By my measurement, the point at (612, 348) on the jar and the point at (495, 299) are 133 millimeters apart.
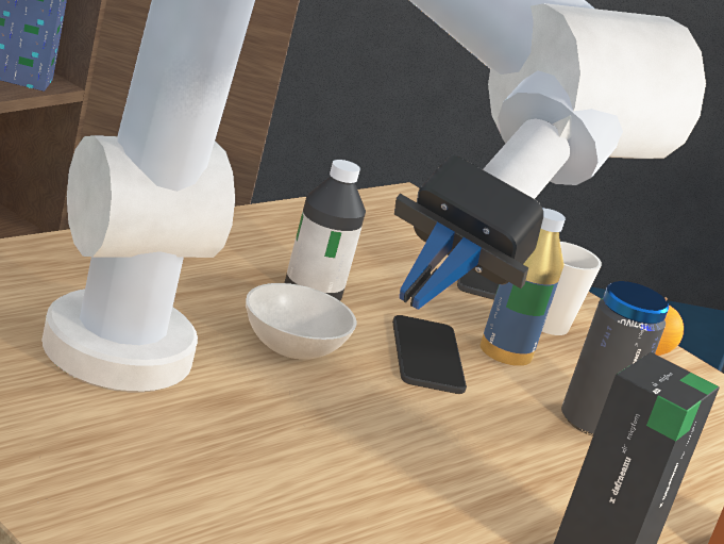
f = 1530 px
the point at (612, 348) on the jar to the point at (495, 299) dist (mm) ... 133
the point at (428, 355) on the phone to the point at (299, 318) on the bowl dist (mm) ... 105
